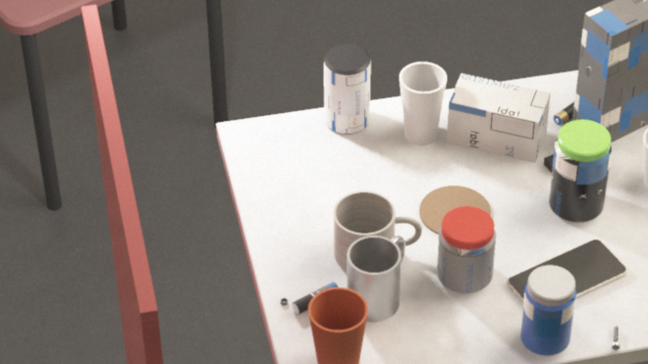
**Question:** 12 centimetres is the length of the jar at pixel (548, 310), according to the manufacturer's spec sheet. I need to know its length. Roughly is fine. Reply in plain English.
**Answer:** Based on your figure, 12 centimetres.

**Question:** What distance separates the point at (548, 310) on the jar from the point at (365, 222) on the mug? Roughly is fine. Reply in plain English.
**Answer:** I get 33 centimetres.

